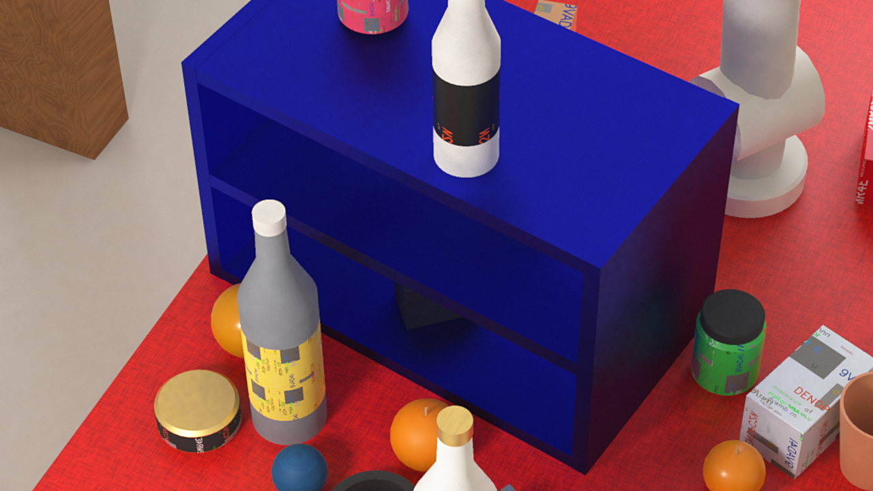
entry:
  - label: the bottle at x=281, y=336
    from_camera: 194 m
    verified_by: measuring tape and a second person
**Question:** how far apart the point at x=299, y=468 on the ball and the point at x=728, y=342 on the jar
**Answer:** About 44cm apart.

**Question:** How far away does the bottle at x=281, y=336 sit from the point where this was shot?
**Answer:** Roughly 194cm. The 194 m figure must have the wrong number or unit.

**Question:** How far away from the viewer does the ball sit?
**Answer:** I'd estimate 199cm.

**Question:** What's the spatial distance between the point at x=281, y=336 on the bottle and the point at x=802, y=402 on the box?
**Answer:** 51cm

